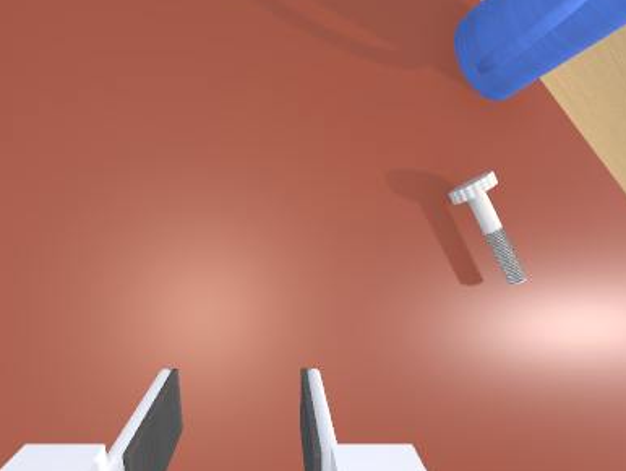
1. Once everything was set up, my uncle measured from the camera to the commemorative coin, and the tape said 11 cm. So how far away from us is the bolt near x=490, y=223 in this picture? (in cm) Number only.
26.6
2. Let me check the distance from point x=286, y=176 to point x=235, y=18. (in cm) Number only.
9.3
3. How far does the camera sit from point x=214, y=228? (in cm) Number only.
18.5
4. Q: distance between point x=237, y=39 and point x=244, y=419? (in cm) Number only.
20.7
